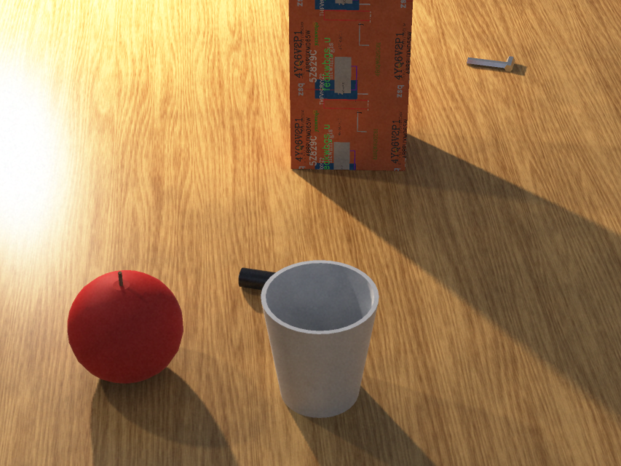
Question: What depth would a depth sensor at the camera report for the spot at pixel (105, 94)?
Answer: 122.4 cm.

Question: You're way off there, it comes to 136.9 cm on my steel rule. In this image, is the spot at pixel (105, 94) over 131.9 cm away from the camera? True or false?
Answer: True.

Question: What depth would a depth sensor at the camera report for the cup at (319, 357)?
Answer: 94.7 cm.

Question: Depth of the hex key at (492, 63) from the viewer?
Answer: 140.5 cm.

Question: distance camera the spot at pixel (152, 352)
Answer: 98.5 cm.

